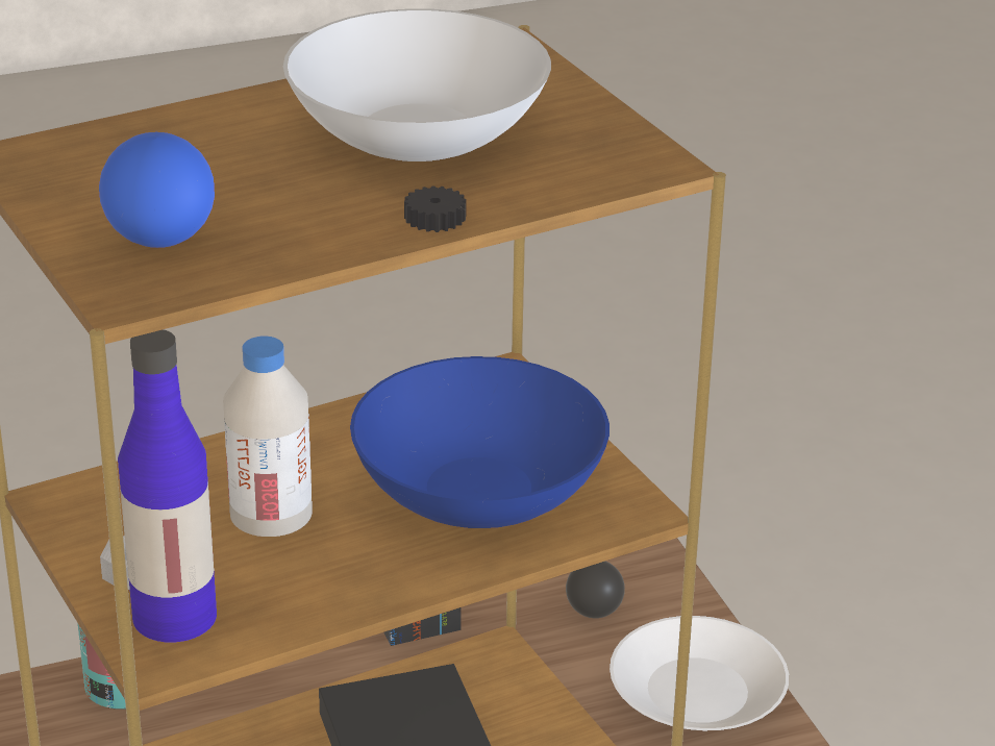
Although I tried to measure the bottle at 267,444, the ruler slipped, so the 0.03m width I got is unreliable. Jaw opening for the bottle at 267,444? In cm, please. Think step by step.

Depth: about 170.0 cm
Edge pixels: (225, 438), (309, 434)
Size in the image = sqrt((309 - 225)^2 + (438 - 434)^2) = 84 px
Focal length: about 2320 px
Physical size = depth * size in the image / focal length = 170.0 * 84 / 2320 = 6.2 cm
